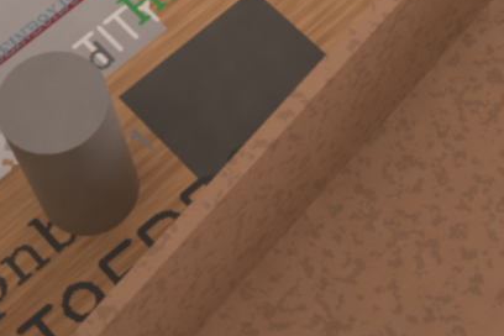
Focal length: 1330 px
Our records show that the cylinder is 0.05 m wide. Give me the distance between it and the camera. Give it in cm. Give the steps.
Physical size ≈ 5.0 cm (as stated)
Edge pixels: (21, 168), (117, 120)
Size in pixels = √((117 - 21)² + (168 - 120)²) = 107 px
Distance = focal length · physical size / size in pixels = 1330 · 5.0 / 107 = 62.1 cm
